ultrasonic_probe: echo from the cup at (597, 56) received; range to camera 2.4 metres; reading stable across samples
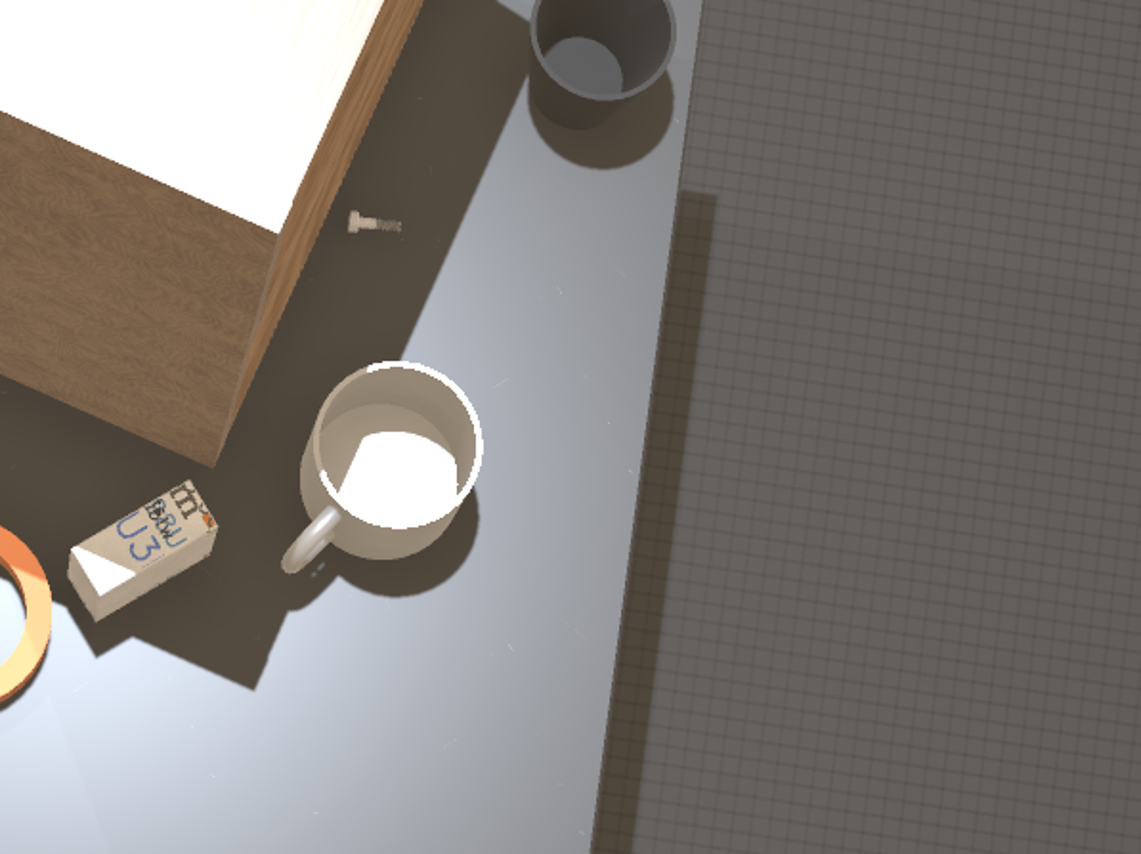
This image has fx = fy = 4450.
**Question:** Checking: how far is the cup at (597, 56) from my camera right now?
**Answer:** 2.4 metres.

